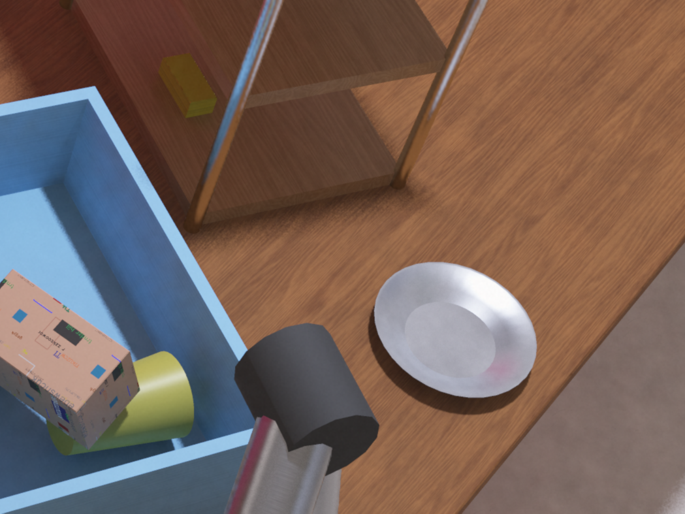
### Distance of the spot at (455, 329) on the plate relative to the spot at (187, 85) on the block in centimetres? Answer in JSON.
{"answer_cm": 35}

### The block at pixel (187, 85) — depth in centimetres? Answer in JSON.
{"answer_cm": 238}

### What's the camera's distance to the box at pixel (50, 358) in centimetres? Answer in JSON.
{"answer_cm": 199}

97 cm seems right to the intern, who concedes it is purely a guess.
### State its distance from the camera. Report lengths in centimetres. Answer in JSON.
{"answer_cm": 199}

